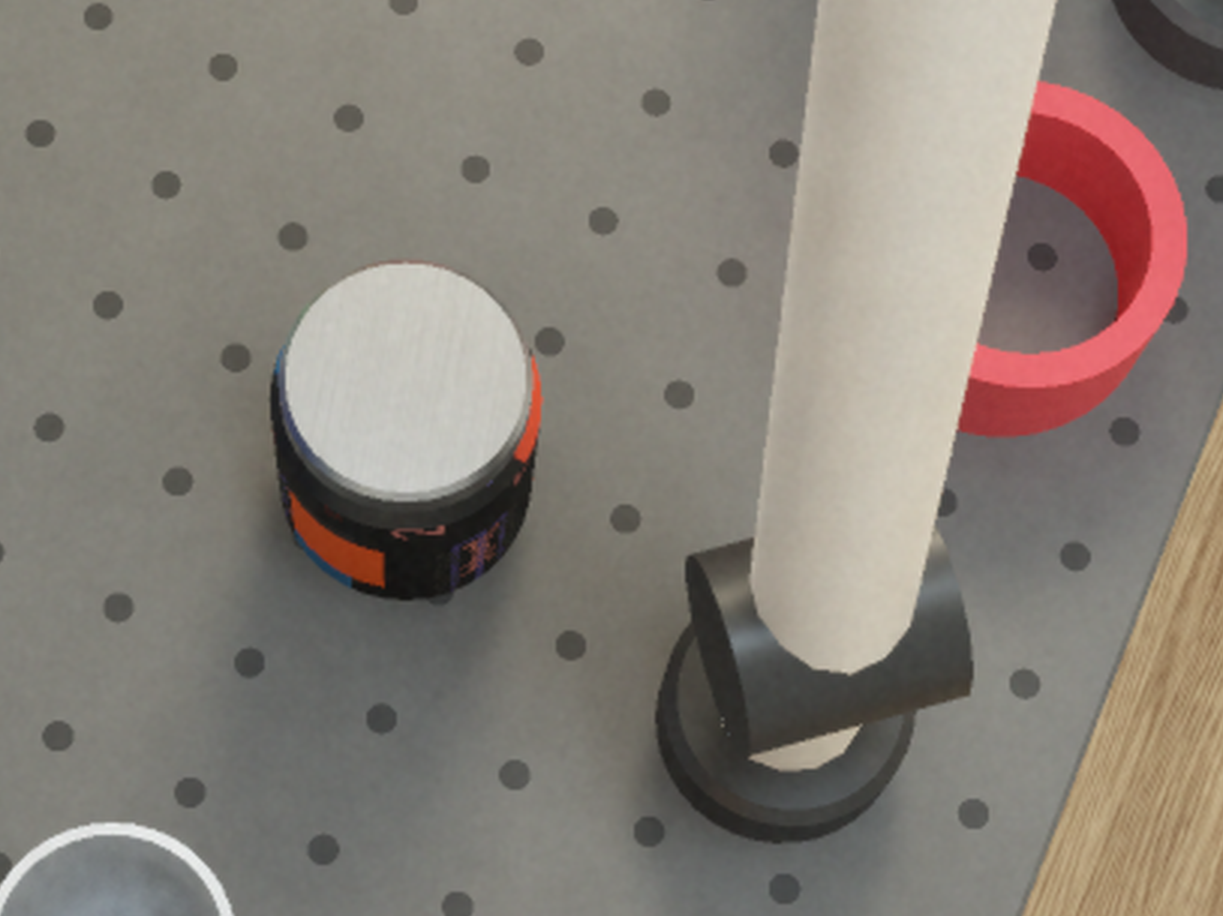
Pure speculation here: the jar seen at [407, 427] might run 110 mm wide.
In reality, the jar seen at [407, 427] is 72 mm wide.
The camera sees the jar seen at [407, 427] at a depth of 903 mm.
